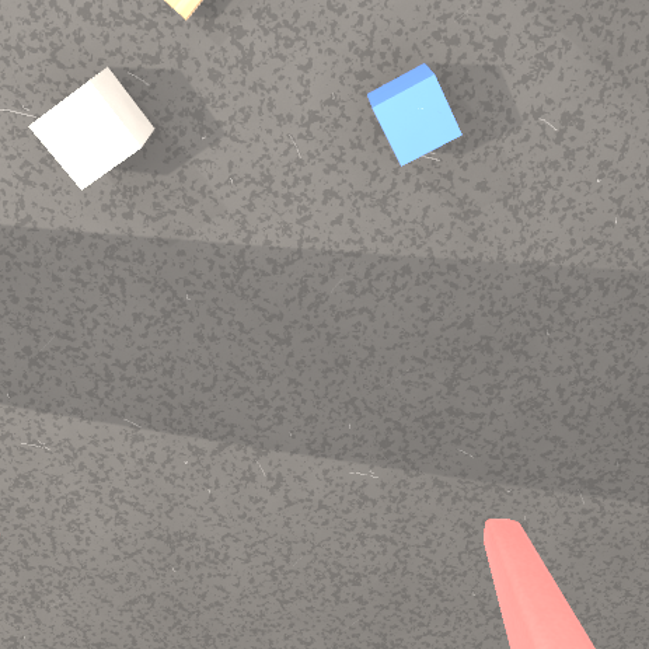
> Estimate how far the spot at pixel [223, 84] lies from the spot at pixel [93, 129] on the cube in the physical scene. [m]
0.07 m
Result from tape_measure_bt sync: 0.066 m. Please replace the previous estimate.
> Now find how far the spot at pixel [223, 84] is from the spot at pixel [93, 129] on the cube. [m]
0.066 m
